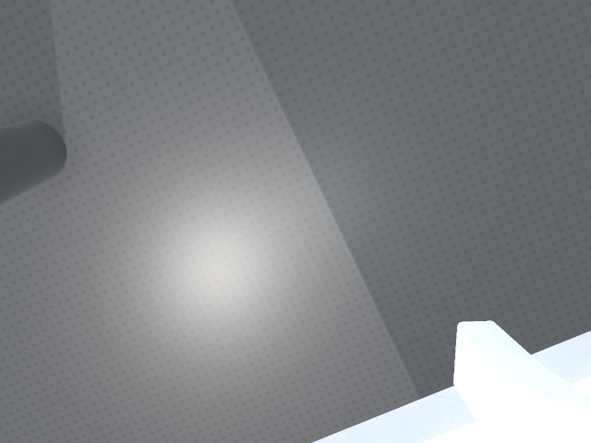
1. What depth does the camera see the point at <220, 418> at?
Somewhere near 934 millimeters.
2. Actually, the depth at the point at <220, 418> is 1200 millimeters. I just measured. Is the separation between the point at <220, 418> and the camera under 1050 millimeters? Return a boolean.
False
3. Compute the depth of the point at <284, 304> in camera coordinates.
The camera is 1132 millimeters from the point at <284, 304>.
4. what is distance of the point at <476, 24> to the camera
Depth: 999 millimeters.
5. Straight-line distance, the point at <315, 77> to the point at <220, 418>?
I get 736 millimeters.
